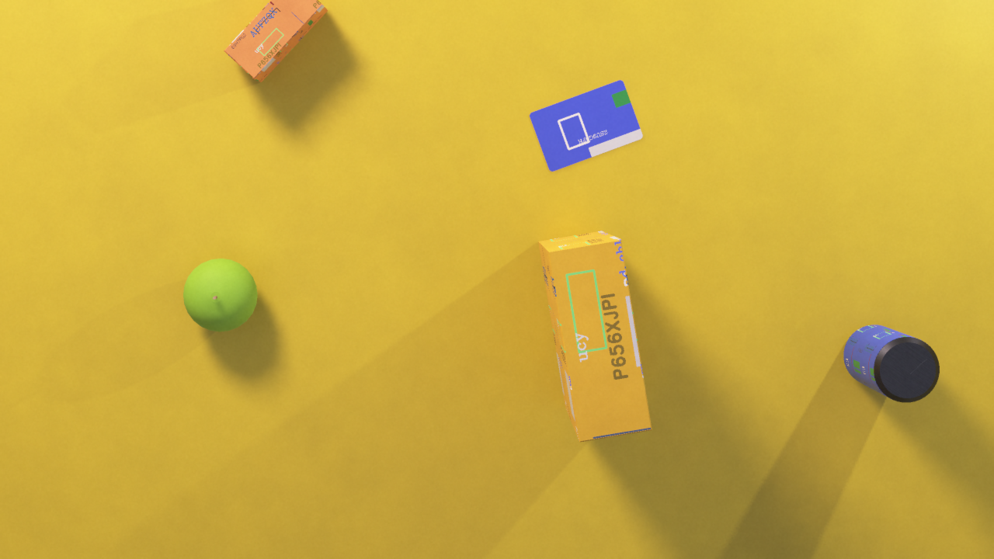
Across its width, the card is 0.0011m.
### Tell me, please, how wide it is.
0.0011m can't be right. It looks like about 0.05m.

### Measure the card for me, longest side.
0.08m

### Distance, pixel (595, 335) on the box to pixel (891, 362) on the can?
0.26m

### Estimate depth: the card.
1.65m

